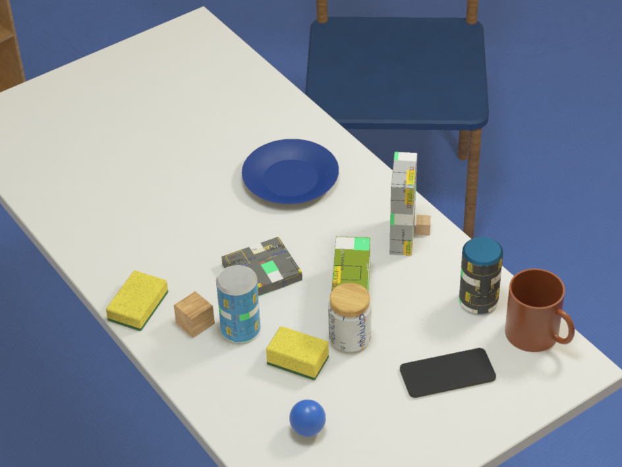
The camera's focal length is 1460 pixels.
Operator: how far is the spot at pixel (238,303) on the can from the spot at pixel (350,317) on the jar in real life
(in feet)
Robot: 0.6
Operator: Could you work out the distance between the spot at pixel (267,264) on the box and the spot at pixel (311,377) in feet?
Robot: 0.8
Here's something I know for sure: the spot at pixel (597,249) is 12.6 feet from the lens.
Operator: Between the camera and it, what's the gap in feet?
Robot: 12.6
